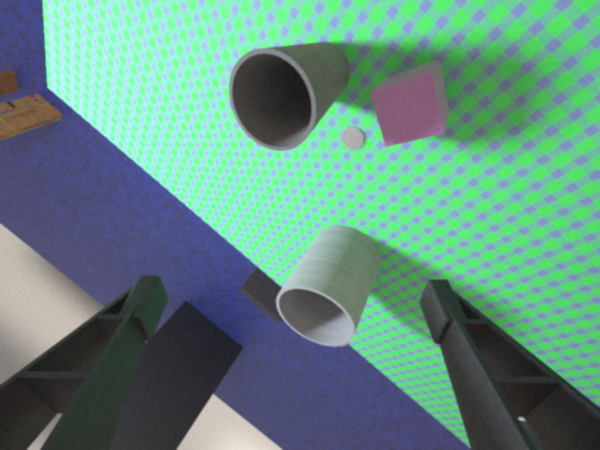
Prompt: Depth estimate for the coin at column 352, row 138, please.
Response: About 30.8 centimetres from the camera.

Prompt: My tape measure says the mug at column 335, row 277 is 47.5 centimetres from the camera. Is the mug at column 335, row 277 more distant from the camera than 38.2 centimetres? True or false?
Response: True.

